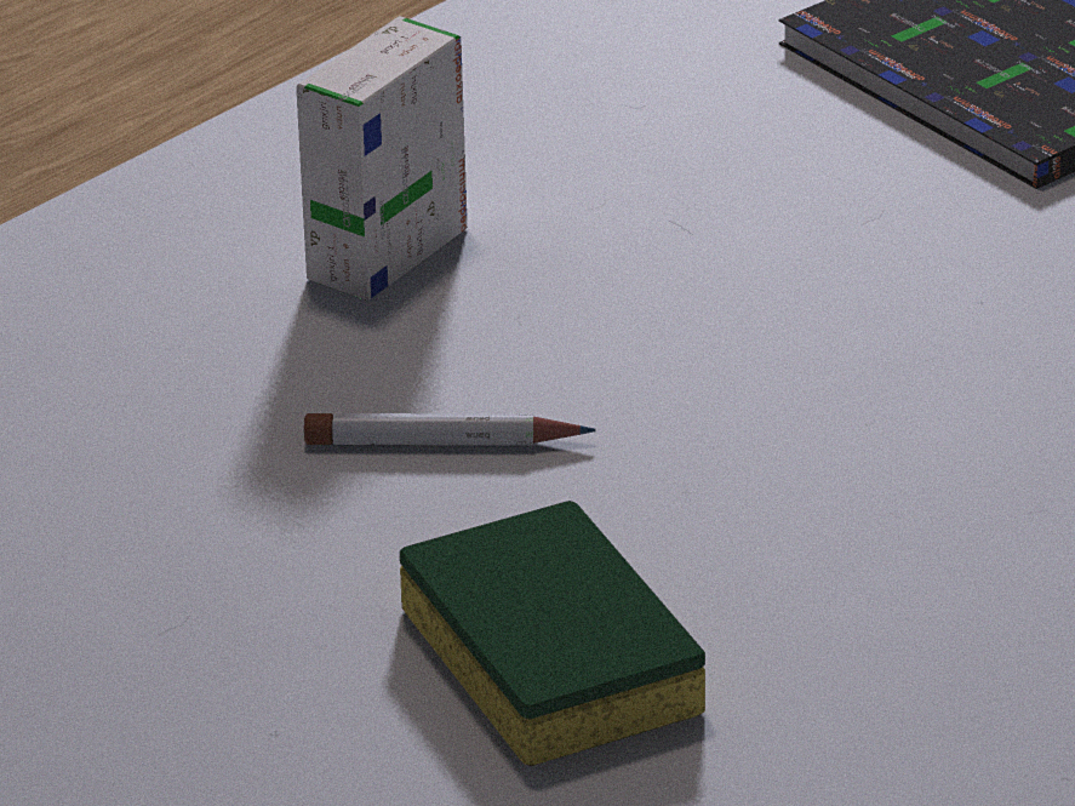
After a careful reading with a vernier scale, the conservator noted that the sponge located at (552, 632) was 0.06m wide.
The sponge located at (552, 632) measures 0.06m across.
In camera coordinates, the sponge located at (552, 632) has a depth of 1.36m.
